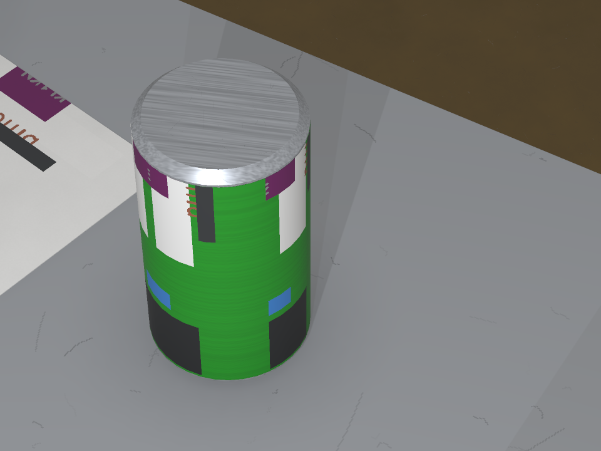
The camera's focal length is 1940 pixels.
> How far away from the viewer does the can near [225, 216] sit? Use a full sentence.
In camera coordinates, the can near [225, 216] has a depth of 0.704 m.
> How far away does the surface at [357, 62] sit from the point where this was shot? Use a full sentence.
Along the camera's viewing axis, the surface at [357, 62] is 1.956 m out.
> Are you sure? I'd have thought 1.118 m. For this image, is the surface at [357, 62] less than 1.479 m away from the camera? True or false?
false
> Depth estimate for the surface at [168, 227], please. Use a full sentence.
Along the camera's viewing axis, the surface at [168, 227] is 0.718 m out.
